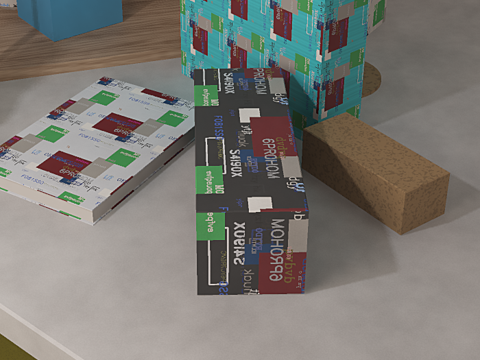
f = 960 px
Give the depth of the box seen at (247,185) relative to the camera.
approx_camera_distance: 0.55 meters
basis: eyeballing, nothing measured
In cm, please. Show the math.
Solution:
Actual span ~ 7.4 cm
Opposite edges: (195, 182), (302, 180)
Apparent span = sqrt((302 - 195)**2 + (182 - 180)**2) = 107 px
Depth = focal length * actual span / apparent span = 960 * 7.4 / 107 = 66.4 cm
